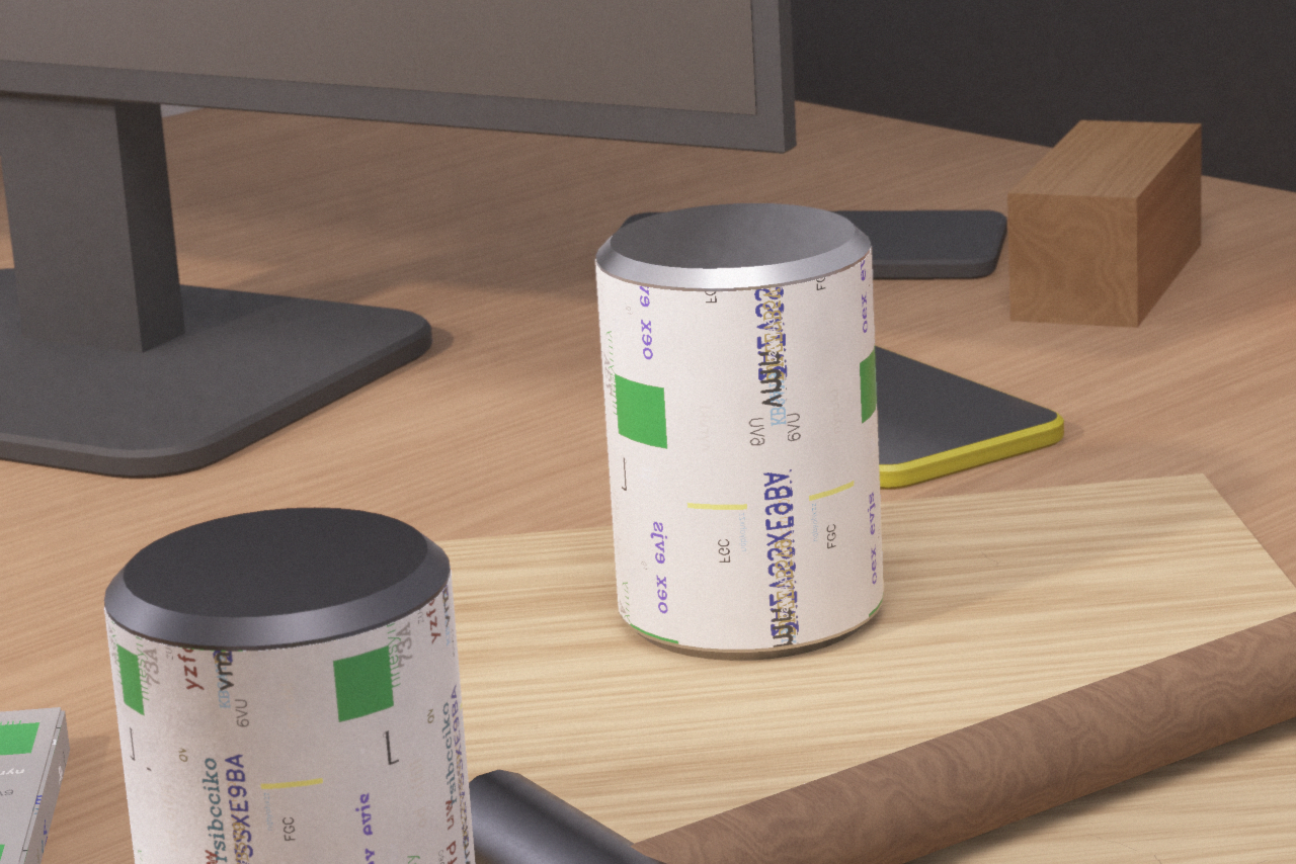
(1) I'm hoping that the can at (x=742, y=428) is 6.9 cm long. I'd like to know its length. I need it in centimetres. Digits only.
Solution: 12.6
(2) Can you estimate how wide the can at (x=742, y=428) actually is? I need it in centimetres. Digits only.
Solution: 7.3
